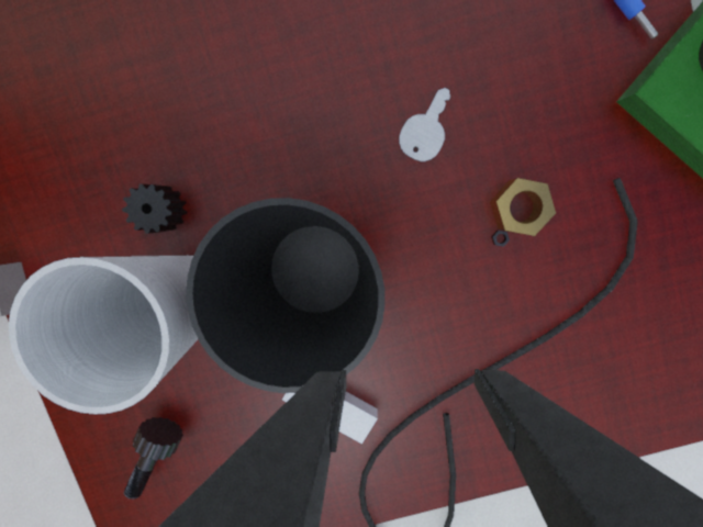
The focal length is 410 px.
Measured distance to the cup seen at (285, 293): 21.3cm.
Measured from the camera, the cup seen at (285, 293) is 21.3cm away.
